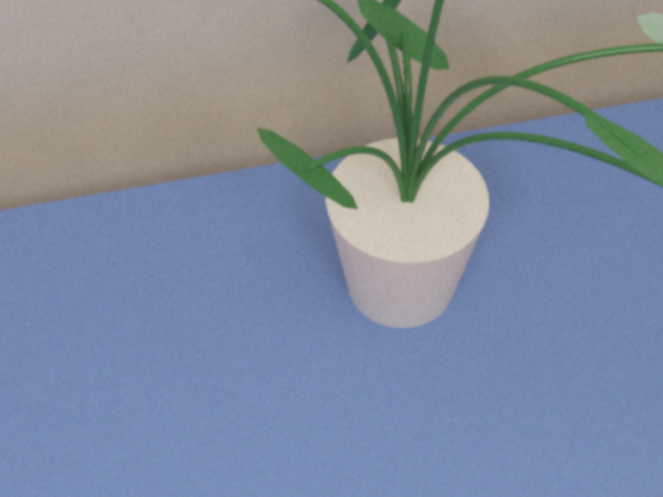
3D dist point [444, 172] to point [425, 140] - 0.06 metres
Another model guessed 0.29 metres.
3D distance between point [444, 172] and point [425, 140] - 0.06 metres
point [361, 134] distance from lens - 0.91 metres
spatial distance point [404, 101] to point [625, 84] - 0.32 metres
